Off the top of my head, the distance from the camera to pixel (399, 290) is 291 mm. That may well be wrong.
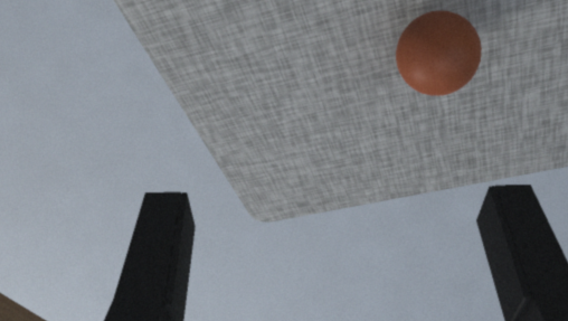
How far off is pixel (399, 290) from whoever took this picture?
522 mm.
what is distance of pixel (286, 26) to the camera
306 mm.
